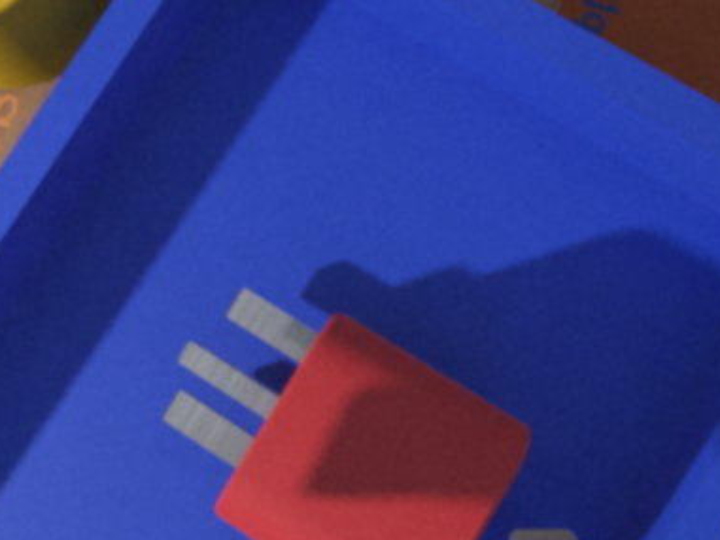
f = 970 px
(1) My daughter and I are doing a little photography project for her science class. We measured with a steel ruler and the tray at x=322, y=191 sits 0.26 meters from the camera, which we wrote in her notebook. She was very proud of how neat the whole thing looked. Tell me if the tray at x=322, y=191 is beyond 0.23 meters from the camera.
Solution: Yes.
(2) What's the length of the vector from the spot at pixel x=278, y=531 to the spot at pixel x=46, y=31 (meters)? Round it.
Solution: 0.14 meters.
